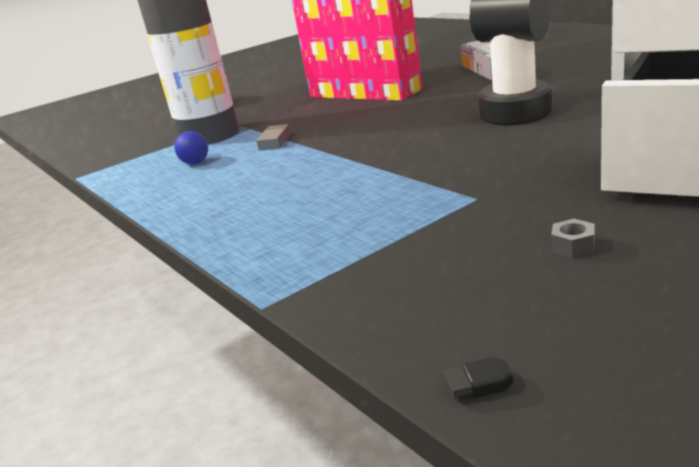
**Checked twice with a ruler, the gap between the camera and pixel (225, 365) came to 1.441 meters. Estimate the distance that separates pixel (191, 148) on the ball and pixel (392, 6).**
It comes to 0.266 meters.

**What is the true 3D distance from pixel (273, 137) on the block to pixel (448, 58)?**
0.352 meters

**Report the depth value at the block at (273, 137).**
It's 0.676 meters away.

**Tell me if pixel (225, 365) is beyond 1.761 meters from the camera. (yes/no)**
no

